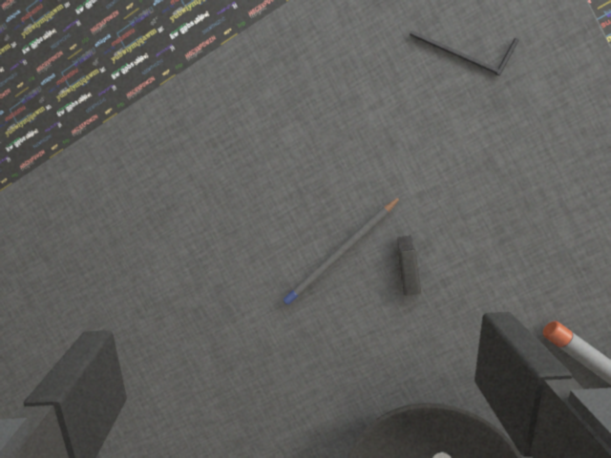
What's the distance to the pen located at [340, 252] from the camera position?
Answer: 35.4 cm
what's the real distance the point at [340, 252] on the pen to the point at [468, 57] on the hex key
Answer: 19 cm
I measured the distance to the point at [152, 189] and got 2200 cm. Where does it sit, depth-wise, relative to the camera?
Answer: That 2200 cm doesn't fit this picture. I'd estimate 38.2 cm.
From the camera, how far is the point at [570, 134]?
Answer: 32.3 cm
